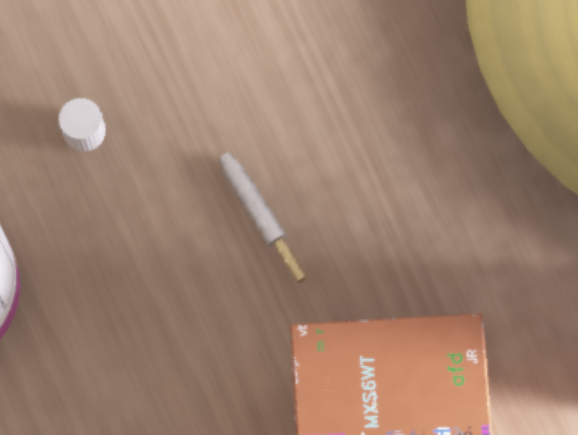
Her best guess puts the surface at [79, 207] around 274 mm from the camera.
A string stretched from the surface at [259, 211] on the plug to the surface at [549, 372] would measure 122 mm.
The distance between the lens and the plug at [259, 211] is 867 mm.
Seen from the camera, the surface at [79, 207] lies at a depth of 877 mm.
